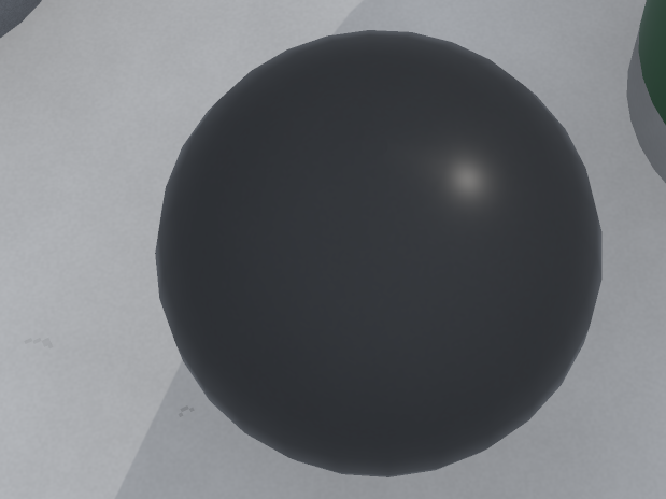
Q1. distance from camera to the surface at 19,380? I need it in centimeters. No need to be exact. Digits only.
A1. 24

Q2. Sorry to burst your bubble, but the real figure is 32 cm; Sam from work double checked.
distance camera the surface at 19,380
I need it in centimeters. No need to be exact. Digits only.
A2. 32

